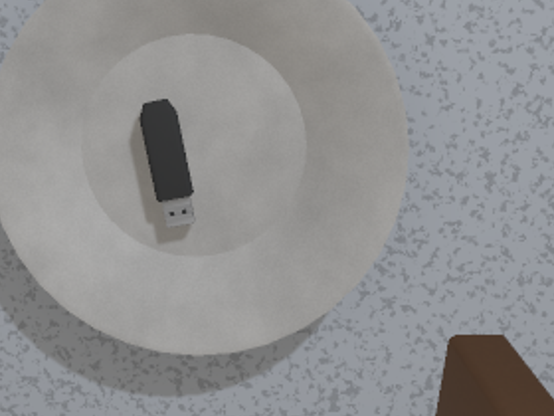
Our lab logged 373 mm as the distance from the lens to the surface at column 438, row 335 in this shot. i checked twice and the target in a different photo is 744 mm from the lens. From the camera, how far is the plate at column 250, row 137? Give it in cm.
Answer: 33.8 cm.
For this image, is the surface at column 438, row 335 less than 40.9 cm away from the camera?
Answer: Yep
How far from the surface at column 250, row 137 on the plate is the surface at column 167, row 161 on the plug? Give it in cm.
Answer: 4.2 cm
